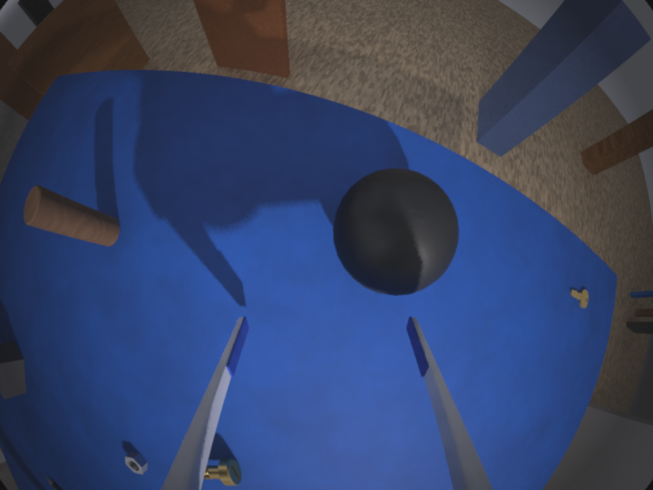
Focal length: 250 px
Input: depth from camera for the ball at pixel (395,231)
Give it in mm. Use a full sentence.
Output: The ball at pixel (395,231) is at a depth of 97 millimeters.
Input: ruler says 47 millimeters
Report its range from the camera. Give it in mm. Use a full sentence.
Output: Measured from the camera, the ball at pixel (395,231) is 47 millimeters away.
